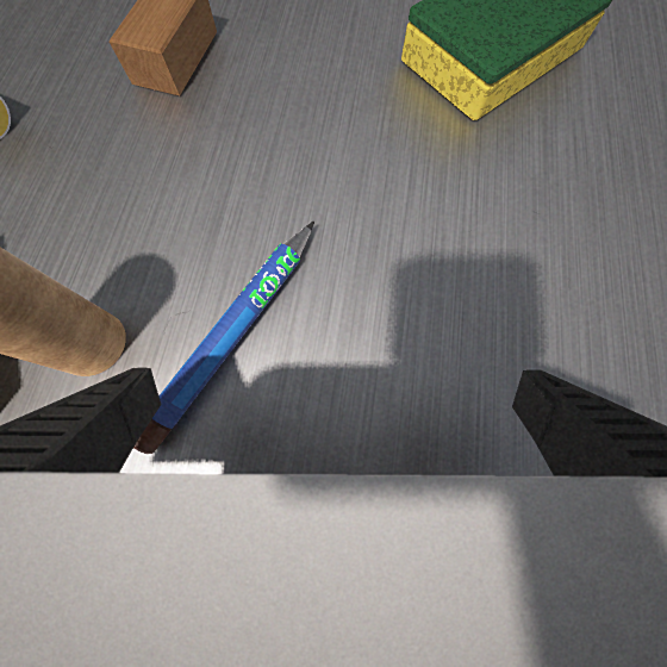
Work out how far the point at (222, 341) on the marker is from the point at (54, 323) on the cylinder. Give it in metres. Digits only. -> 0.052
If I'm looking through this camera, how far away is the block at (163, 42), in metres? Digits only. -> 0.172
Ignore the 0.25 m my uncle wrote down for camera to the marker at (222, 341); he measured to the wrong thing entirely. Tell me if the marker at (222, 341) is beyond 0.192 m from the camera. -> No
